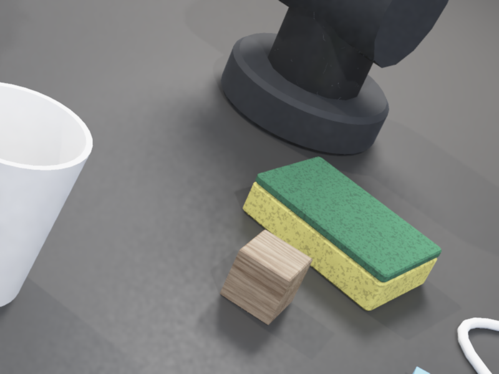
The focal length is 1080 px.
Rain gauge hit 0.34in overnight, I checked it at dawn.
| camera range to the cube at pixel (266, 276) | 23.6in |
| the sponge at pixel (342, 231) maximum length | 4.8in |
